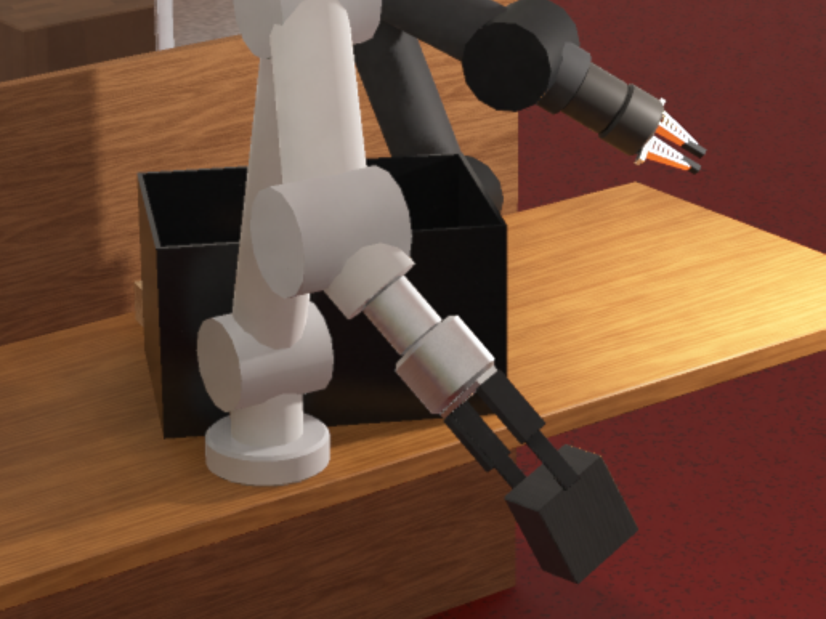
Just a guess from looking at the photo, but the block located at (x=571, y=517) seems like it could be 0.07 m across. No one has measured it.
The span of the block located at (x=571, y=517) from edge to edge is 0.1 m.
